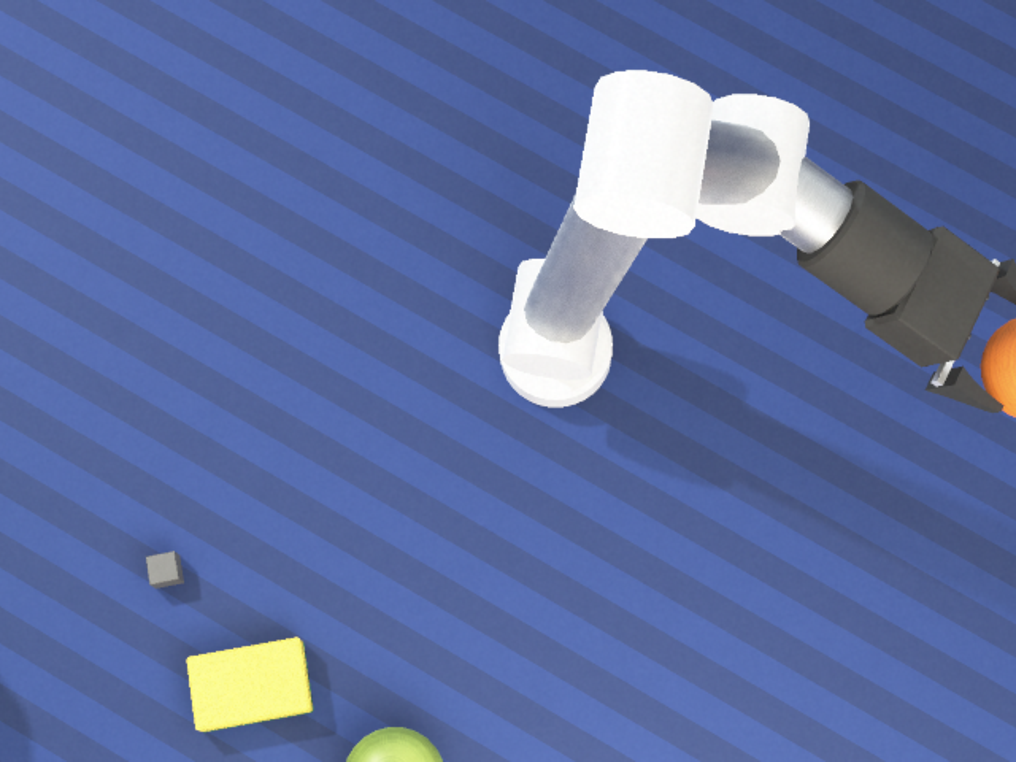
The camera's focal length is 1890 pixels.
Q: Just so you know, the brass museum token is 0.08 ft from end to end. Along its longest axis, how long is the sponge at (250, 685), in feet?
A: Approximately 0.3 ft.
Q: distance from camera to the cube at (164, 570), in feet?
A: Approximately 5 ft.
